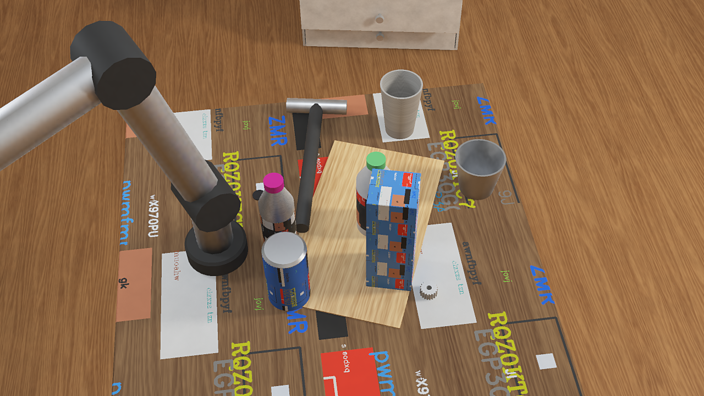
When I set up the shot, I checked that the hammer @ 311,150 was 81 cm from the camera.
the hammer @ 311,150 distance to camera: 81 cm
